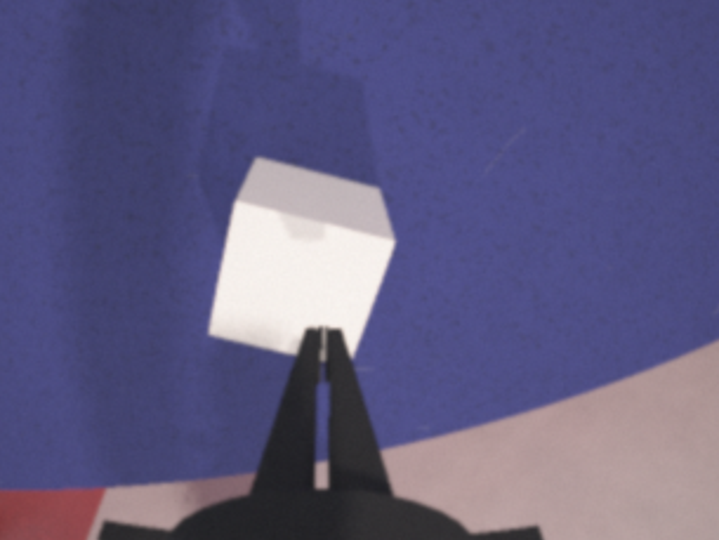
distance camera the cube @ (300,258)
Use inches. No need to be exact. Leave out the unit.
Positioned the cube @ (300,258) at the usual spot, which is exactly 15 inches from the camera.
15

